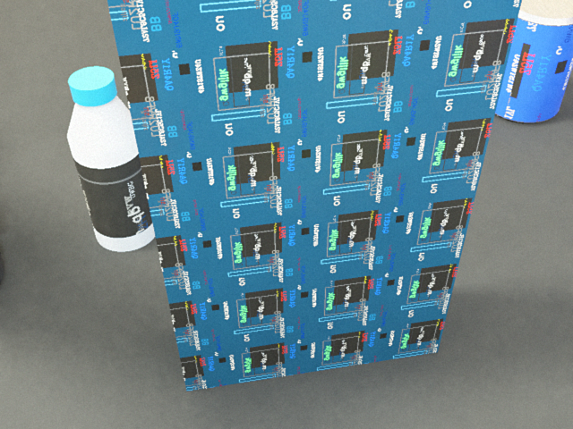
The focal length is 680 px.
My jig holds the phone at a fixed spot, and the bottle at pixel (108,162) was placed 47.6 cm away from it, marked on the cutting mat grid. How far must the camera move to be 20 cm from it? 27.6 cm
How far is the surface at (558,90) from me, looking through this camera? 63.3 cm
